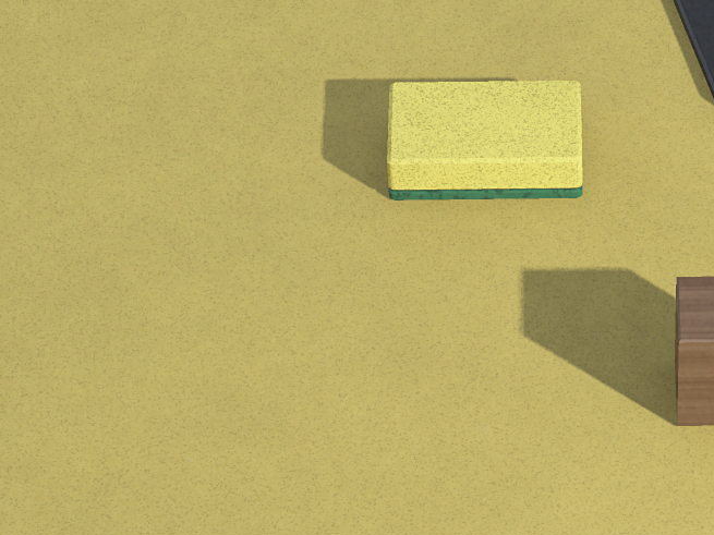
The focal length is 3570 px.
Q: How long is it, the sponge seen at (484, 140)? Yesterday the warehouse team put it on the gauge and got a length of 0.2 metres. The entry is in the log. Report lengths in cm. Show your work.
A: True size = 20.0 cm (from the question)
No estimate is needed, so the answer is 20.0 cm.
